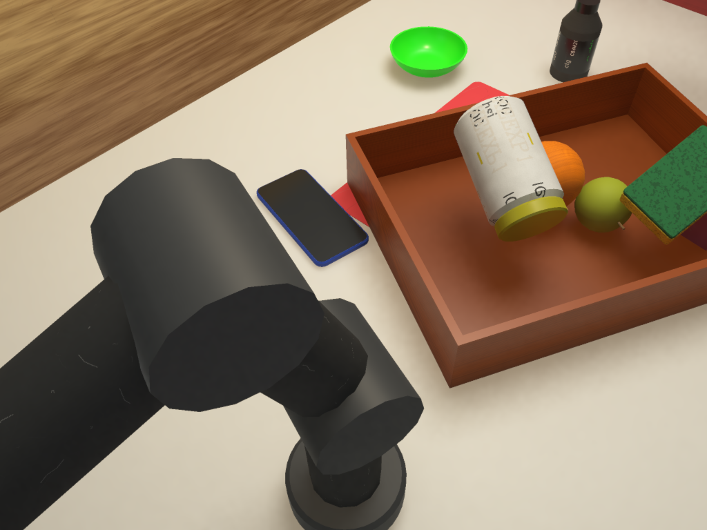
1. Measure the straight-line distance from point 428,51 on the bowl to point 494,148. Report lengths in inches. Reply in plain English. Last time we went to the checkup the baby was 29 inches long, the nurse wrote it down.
Straight-line distance, point 428,51 on the bowl to point 494,148: 15.4 inches.
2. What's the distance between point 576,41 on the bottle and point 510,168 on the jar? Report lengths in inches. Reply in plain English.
In the real scene, point 576,41 on the bottle and point 510,168 on the jar are separated by 14 inches, point to point.
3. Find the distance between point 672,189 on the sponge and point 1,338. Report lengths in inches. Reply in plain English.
Measured point to point, point 672,189 on the sponge and point 1,338 are 27.3 inches apart.
